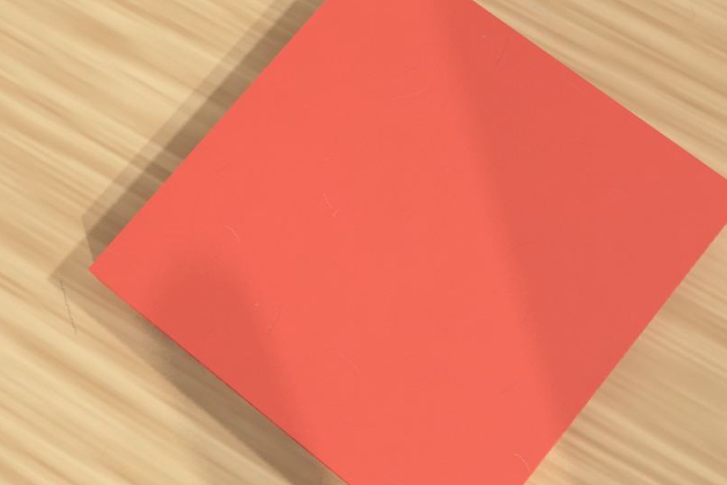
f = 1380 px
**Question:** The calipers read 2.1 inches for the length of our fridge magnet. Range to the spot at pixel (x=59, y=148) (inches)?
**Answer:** 12.7 inches.

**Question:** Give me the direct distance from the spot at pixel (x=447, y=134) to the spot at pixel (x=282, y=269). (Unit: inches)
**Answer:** 1.9 inches.

